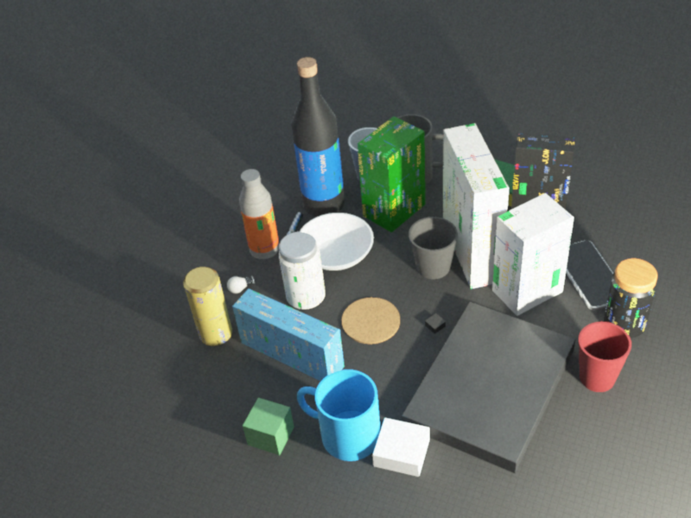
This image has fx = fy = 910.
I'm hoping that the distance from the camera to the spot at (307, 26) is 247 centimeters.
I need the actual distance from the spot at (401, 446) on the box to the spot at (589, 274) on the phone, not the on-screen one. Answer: 46 centimeters.
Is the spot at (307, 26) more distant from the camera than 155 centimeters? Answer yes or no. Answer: Yes.
